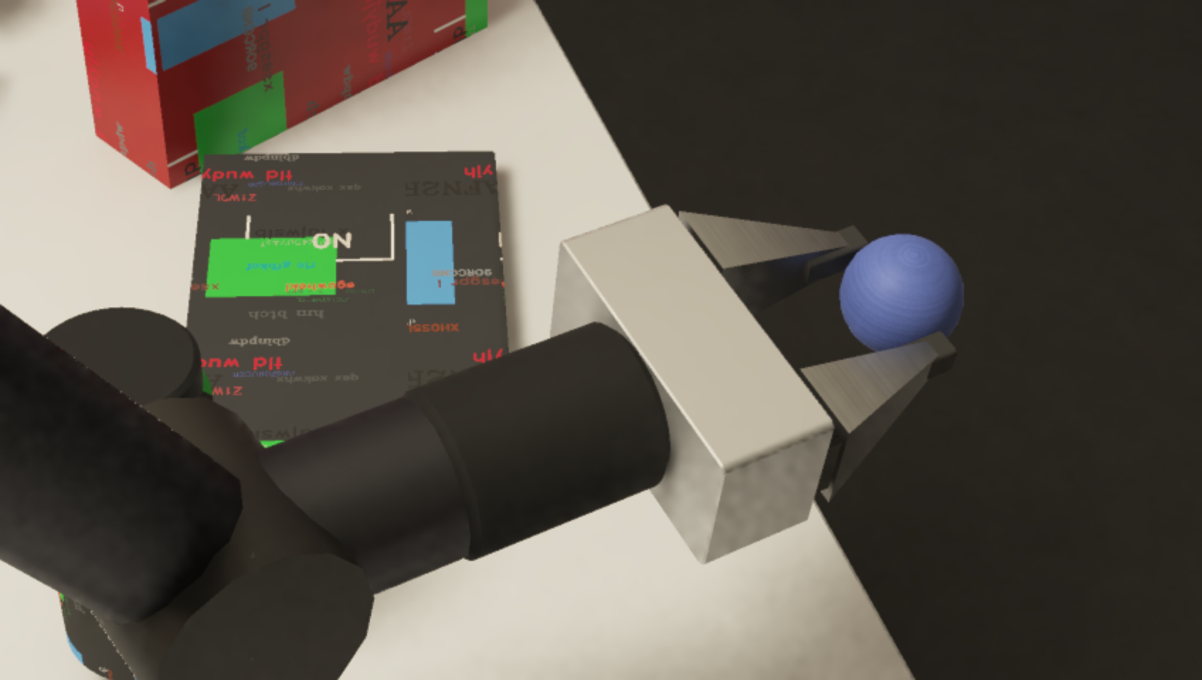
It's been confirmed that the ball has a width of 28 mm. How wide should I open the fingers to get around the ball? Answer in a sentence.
The answer is 28 mm.
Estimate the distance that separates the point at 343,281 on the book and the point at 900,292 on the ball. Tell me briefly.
241 mm
